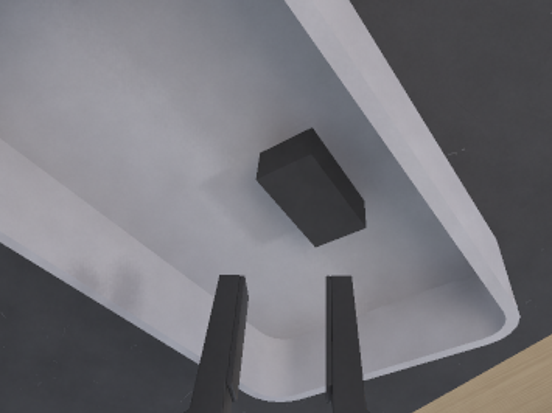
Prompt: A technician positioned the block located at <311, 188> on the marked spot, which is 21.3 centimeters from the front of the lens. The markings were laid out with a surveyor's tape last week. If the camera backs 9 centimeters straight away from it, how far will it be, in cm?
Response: 30.3 centimeters.

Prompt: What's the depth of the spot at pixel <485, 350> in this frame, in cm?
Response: ~32.8 centimeters.

